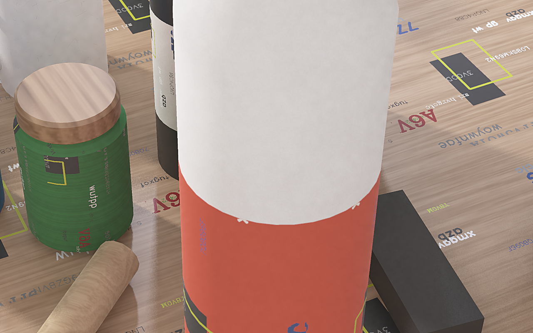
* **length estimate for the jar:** 10.8 centimetres
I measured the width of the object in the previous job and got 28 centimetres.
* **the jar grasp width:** 6 centimetres
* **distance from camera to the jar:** 62.1 centimetres
